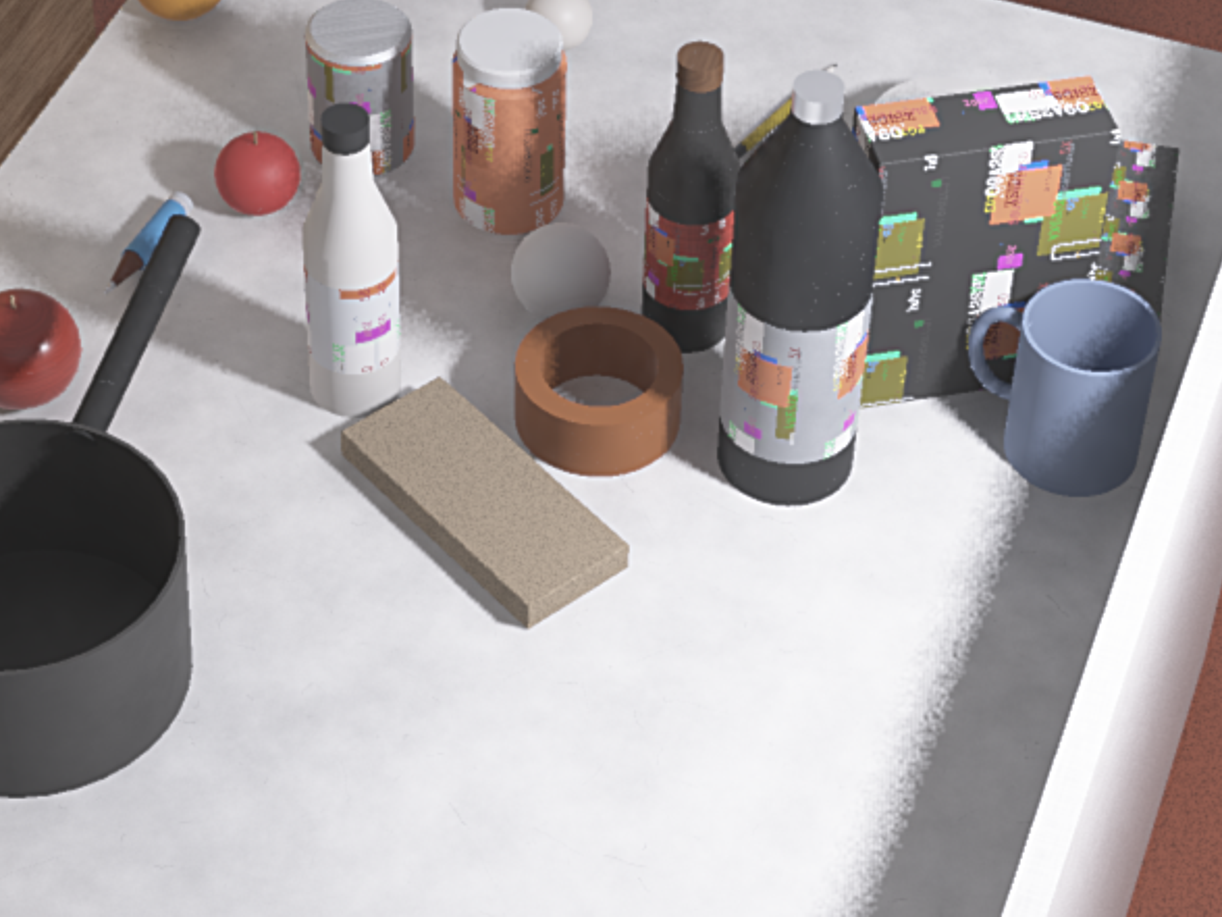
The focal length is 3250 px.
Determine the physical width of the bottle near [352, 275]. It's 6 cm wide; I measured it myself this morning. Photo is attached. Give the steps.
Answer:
True span: about 6.0 cm (as stated)
There's nothing to calculate: the width is 6.0 cm.
